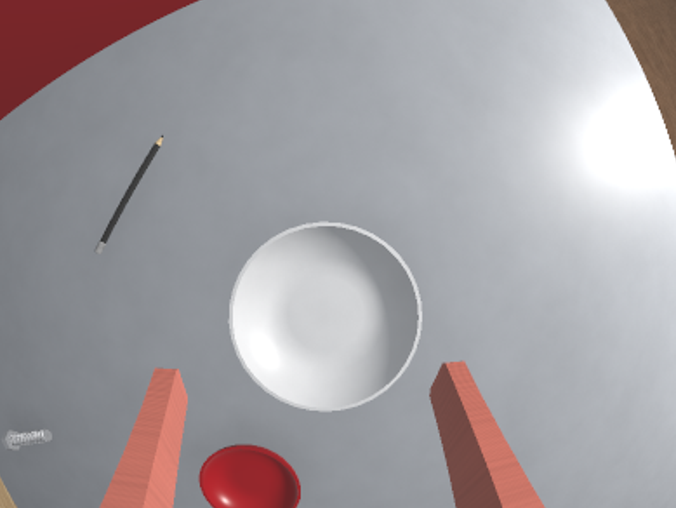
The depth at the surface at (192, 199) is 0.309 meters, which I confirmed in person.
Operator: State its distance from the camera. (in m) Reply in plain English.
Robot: The distance from the camera to the surface at (192, 199) is 0.309 meters.
